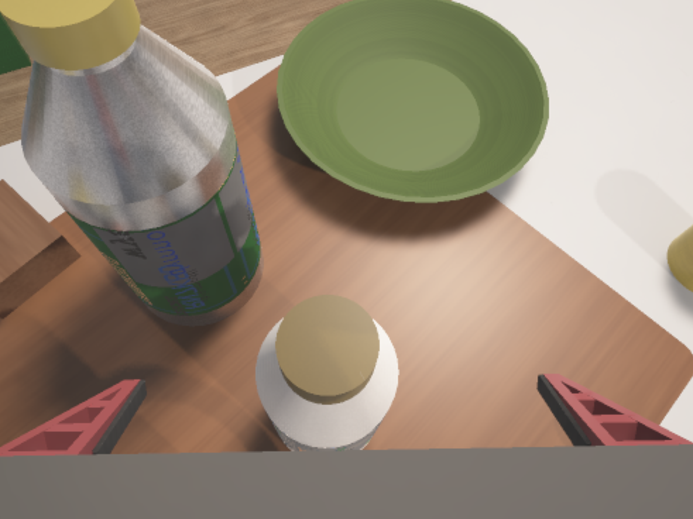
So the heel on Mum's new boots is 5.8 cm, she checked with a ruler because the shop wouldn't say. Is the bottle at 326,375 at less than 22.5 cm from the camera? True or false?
true

